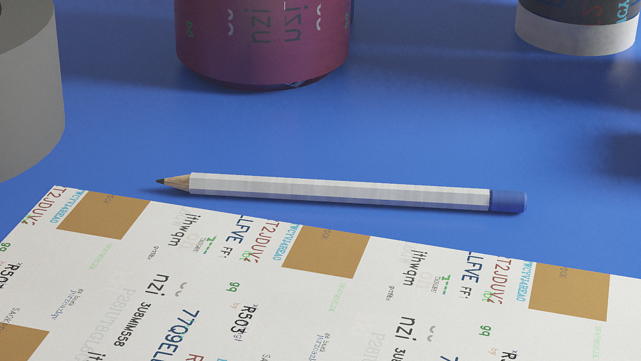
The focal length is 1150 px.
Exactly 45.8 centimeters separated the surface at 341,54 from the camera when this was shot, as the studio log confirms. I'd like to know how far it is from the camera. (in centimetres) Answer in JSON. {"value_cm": 45.8}
